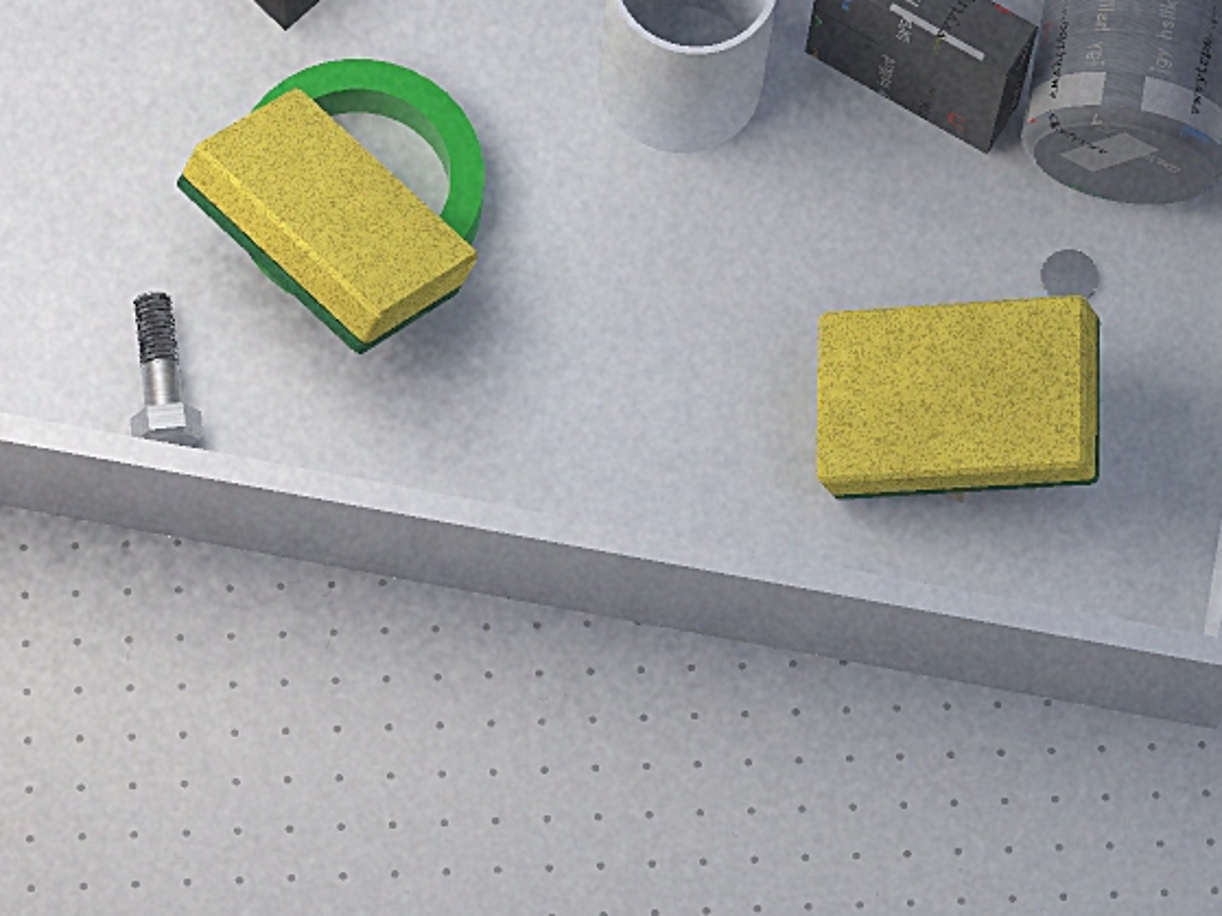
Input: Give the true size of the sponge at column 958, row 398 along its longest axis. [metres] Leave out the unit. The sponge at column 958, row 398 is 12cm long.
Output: 0.12
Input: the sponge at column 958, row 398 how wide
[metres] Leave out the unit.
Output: 0.08
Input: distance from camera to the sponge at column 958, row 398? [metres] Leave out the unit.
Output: 2.69
